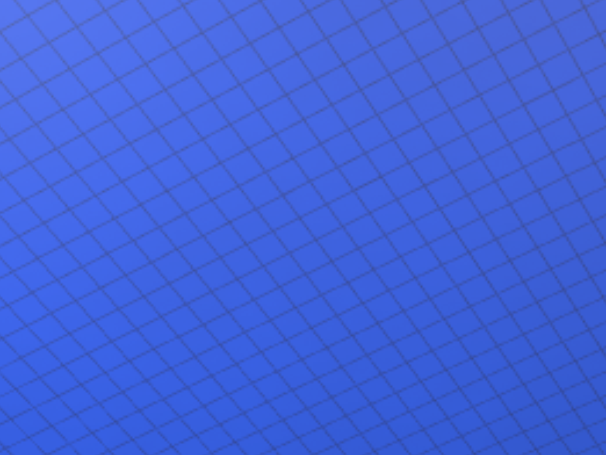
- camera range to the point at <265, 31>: 405 millimeters
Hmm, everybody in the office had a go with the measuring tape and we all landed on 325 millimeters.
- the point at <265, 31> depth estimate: 325 millimeters
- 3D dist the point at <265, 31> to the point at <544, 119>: 79 millimeters
